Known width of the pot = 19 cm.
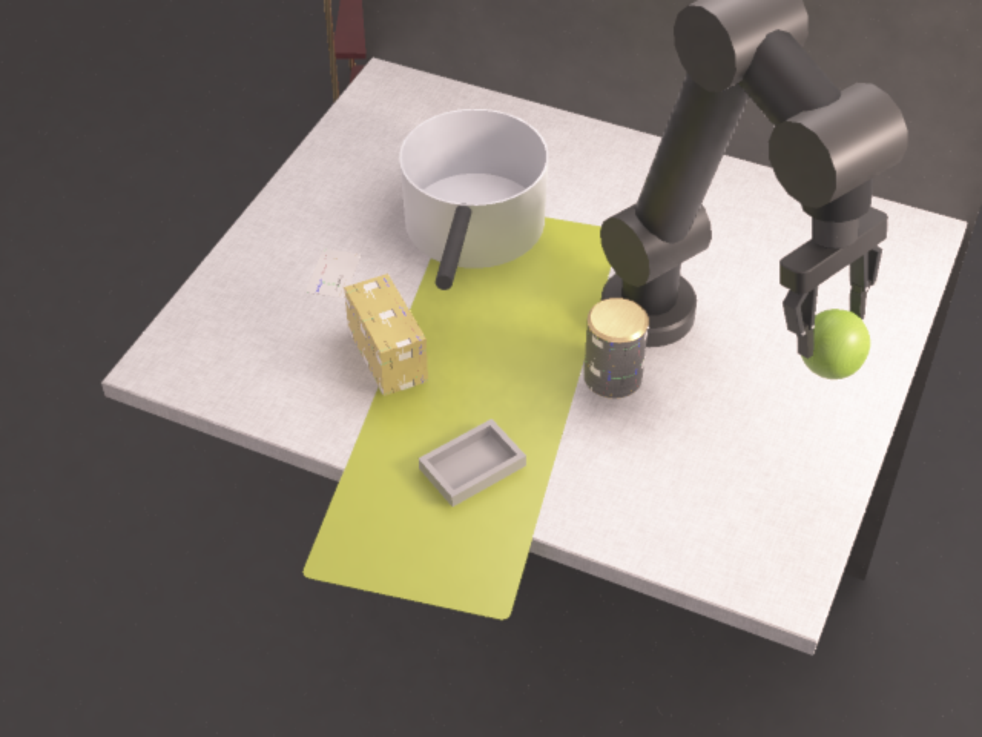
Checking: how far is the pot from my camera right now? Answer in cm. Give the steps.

Real span ≈ 19.0 cm (as stated)
Endpoints: (406, 218), (548, 154)
Apparent span = √((548 - 406)² + (218 - 154)²) = 156 px
Focal length ≈ 1540 px
Distance from the camera = focal length × real span / apparent span = 1540 × 19.0 / 156 = 187.6 cm
